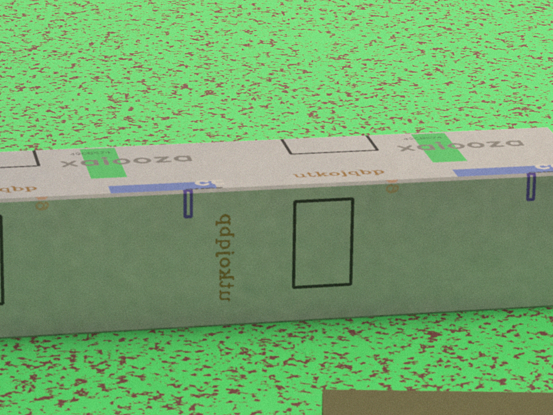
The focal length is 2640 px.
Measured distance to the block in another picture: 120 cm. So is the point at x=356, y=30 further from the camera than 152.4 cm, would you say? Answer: No.
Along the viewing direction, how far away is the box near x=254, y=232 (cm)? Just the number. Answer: 70.6
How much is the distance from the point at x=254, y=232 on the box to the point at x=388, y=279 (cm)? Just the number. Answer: 4
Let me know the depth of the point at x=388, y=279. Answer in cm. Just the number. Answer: 71.8
